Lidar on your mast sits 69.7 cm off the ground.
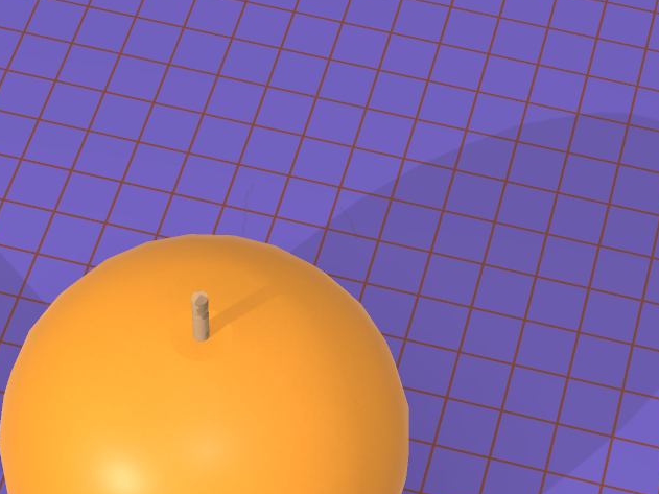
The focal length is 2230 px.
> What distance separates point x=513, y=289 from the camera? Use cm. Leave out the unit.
42.3
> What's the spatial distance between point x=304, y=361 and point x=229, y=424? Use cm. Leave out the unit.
1.6
